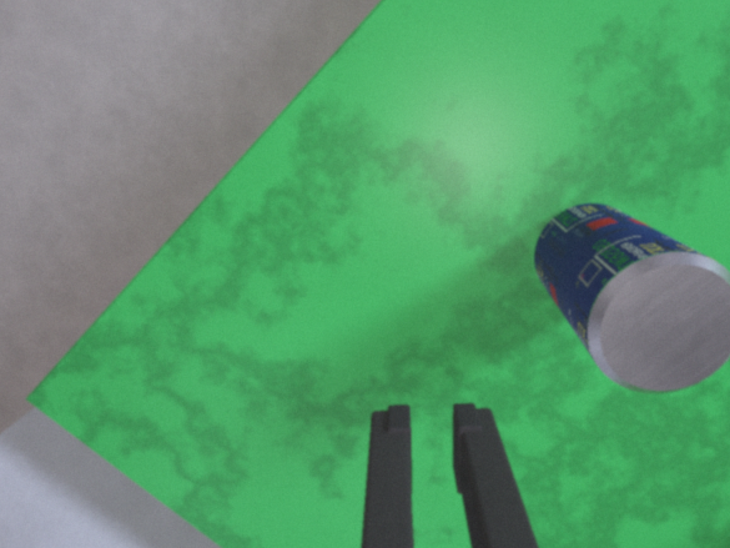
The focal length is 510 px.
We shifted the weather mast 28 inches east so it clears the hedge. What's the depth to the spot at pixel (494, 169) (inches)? 12.3
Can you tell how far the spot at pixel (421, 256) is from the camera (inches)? 13.2
